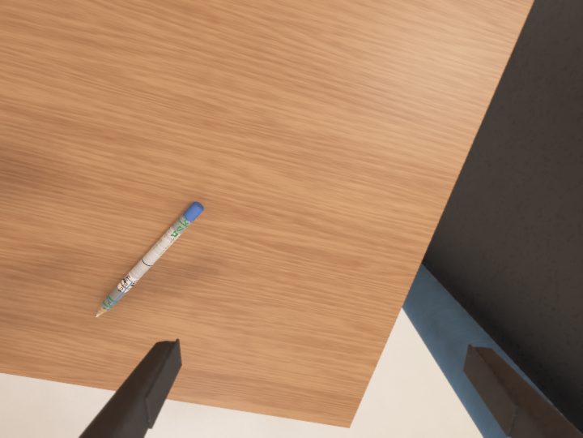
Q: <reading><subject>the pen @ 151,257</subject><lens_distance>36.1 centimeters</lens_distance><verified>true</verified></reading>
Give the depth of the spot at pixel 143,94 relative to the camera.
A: Approximately 31.9 centimeters.
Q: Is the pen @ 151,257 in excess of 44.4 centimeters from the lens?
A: No.
